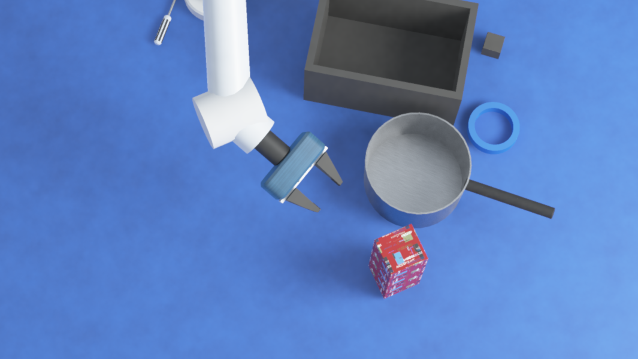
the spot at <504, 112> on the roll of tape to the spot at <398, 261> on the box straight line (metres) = 0.45
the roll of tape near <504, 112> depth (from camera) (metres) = 3.05
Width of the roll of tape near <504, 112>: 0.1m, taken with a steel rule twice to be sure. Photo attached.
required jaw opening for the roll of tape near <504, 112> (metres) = 0.1
